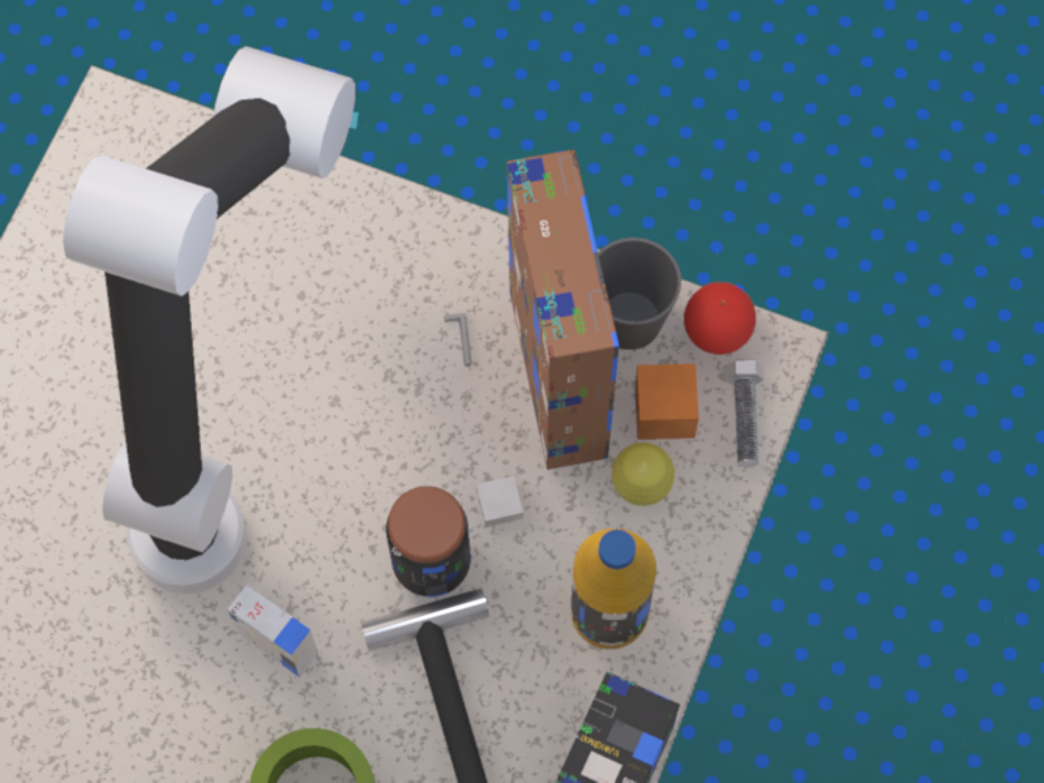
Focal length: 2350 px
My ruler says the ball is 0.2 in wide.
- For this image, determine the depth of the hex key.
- Roughly 7.1 feet.
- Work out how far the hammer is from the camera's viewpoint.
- Roughly 6.7 feet.
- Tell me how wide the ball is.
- It looks closer to 0.2 feet, so I'd double-check that 0.2 in.
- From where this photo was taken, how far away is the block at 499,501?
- Roughly 6.9 feet.
